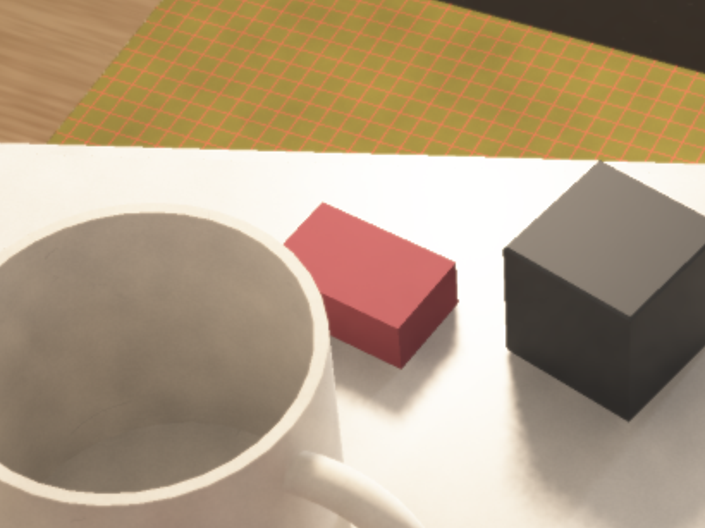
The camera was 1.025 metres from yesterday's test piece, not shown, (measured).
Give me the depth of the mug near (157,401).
0.615 metres

